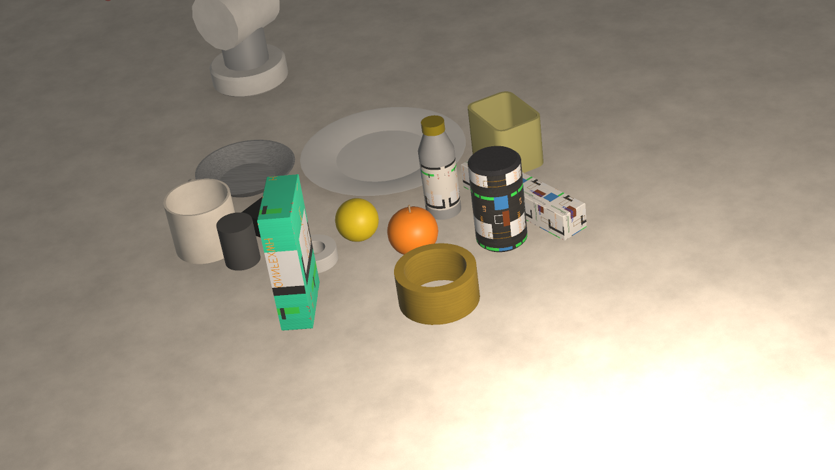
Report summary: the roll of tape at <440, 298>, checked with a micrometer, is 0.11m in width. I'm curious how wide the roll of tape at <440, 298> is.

0.11m wide.

